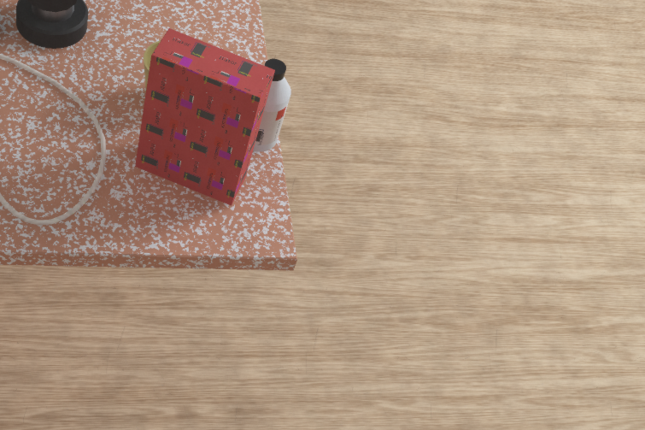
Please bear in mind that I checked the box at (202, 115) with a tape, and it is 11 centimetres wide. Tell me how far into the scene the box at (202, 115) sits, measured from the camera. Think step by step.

True size = 11.0 cm, as given
Edge pixels: (145, 95), (256, 139)
Size in the image = sqrt((256 - 145)^2 + (139 - 95)^2) = 119 px
Focal length ≈ 1080 px
Depth = focal length * true size / size in the image = 1080 * 11.0 / 119 = 99.8 cm
